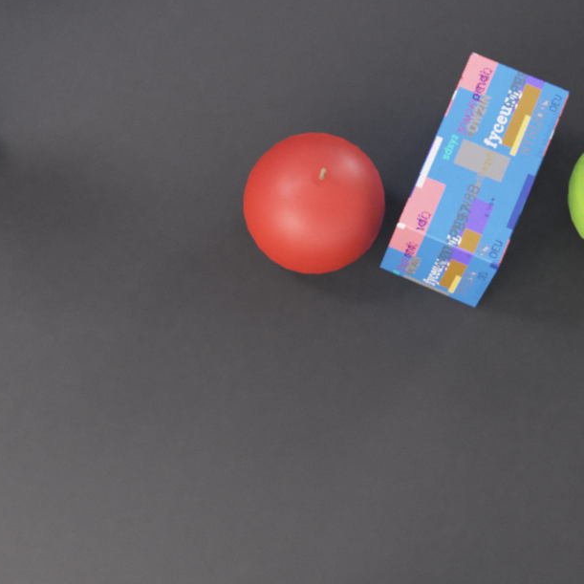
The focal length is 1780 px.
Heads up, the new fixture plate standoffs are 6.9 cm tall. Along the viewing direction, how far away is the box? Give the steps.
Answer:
Real size ~ 6.2 cm
Opposite edges: (426, 158), (525, 200)
Size in the image = sqrt((525 - 426)**2 + (200 - 158)**2) = 108 px
Distance from the camera = focal length * real size / size in the image = 1780 * 6.2 / 108 = 102.2 cm
